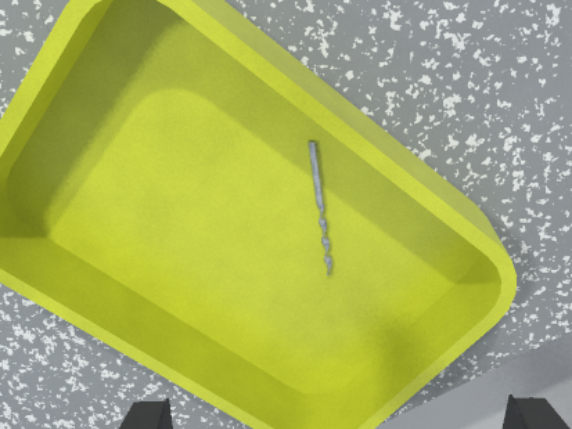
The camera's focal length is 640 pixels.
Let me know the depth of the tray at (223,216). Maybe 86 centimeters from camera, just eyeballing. Maybe 24.5 centimeters.
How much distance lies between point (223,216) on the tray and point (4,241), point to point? approx 8 centimeters
